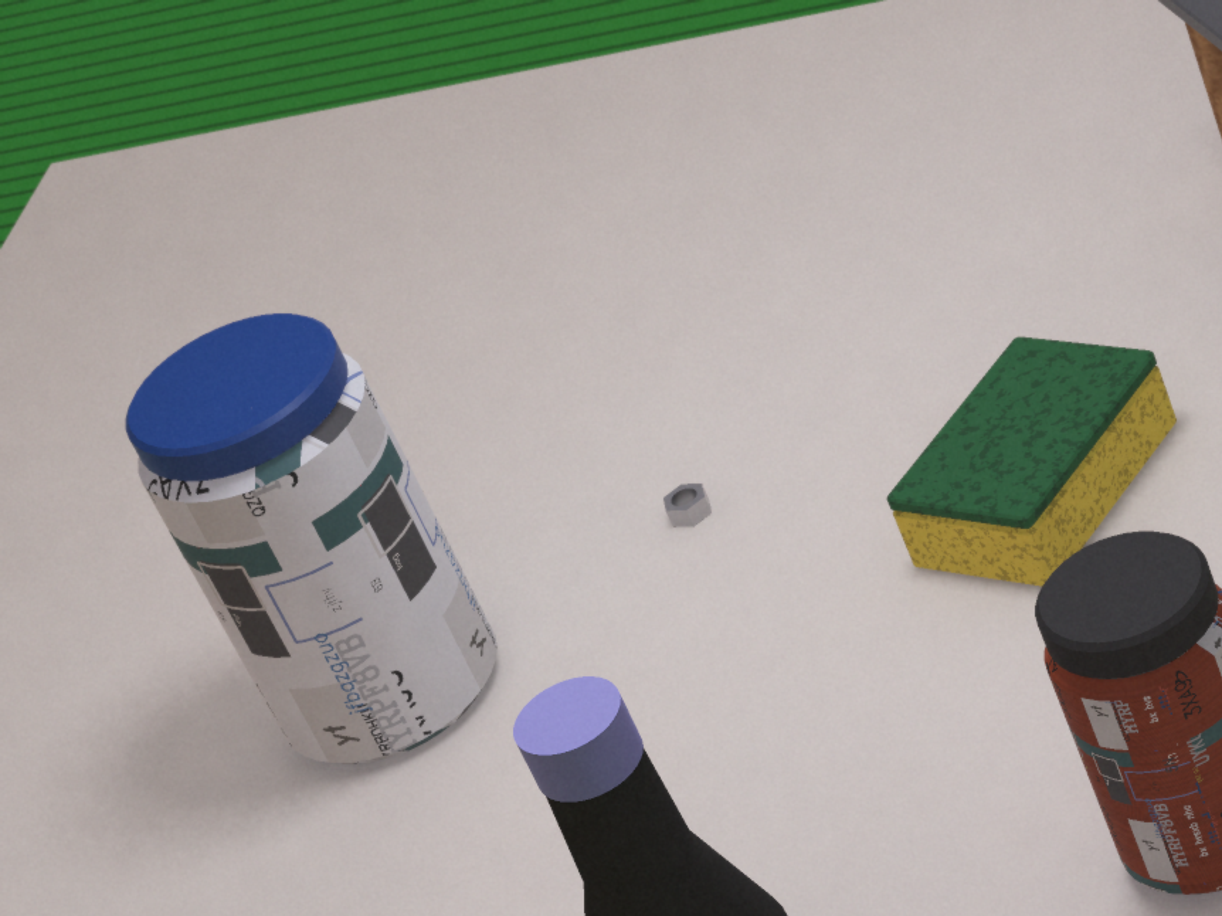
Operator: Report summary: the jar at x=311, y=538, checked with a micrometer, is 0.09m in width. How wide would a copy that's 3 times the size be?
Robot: 0.27m
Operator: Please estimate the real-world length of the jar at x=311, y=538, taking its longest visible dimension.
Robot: approximately 0.18m
